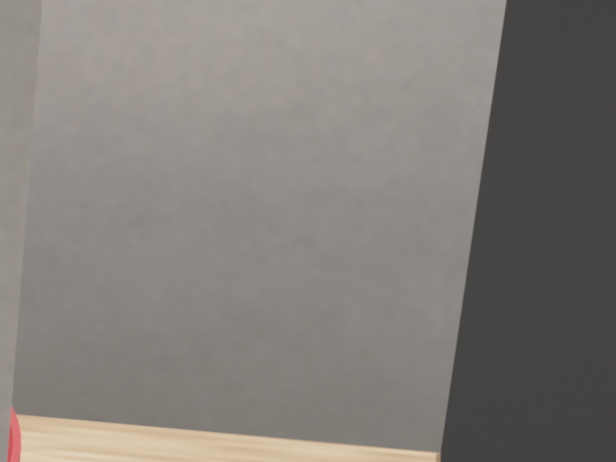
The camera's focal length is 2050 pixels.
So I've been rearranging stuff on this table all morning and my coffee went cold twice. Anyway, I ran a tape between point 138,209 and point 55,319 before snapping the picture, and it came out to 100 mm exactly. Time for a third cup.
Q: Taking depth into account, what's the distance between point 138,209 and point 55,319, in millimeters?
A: Straight-line distance, point 138,209 to point 55,319: 100 mm.
